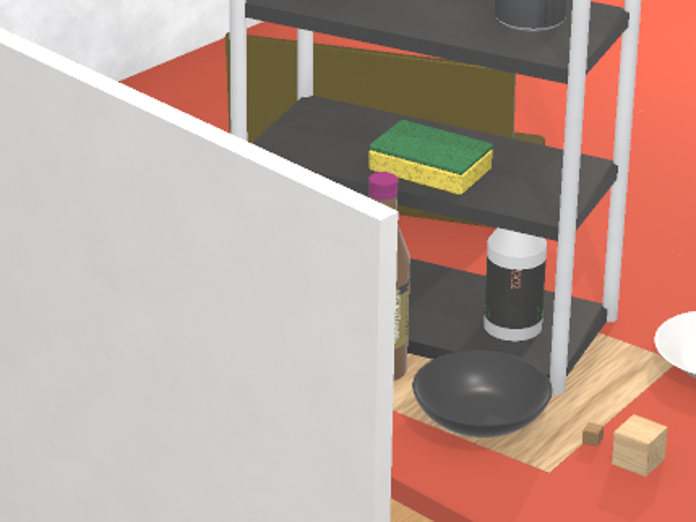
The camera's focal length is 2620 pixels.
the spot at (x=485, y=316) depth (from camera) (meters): 2.85
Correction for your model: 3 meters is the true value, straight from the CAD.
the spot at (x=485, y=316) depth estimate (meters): 3
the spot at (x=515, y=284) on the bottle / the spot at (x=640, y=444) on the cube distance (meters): 0.27
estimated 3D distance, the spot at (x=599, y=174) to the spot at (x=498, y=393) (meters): 0.27
